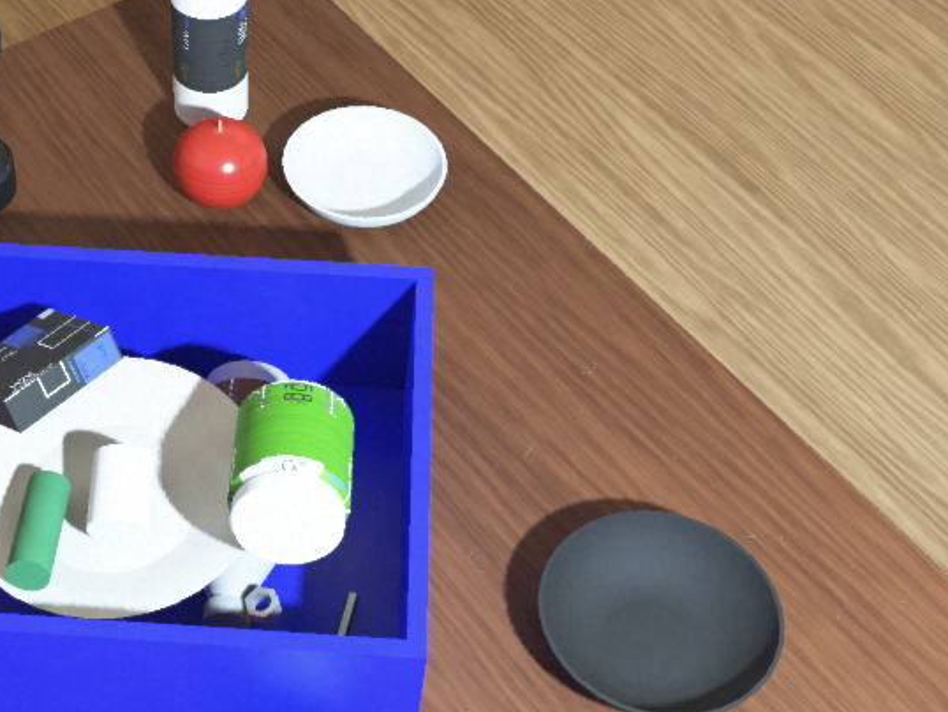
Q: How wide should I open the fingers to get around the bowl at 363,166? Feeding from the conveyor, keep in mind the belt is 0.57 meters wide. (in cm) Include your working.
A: Distance from the camera ≈ 141.7 cm
Edge pixels: (284, 166), (446, 166)
Apparent size = 446 − 284 = 162 px
Focal length ≈ 1820 px
Real size = distance from the camera × apparent size / focal length = 141.7 × 162 / 1820 = 12.6 cm
